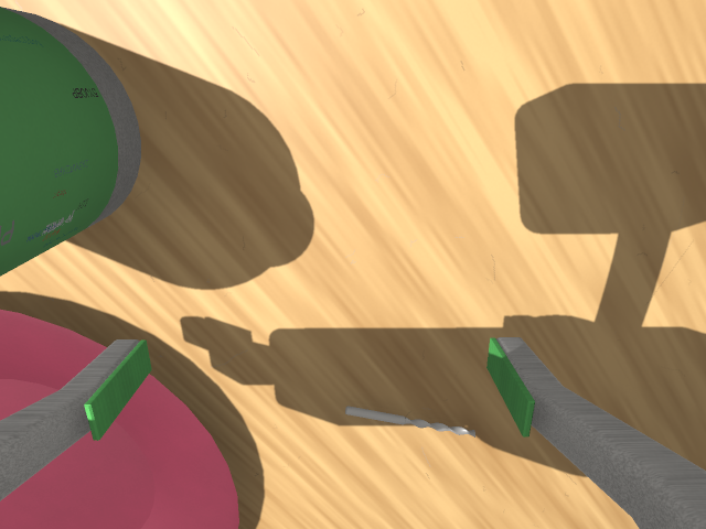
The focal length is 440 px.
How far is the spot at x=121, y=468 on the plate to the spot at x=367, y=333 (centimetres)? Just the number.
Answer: 12.4
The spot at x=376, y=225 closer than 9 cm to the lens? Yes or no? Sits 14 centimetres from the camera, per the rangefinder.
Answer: No.
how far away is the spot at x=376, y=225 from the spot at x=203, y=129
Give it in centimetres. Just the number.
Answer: 5.9
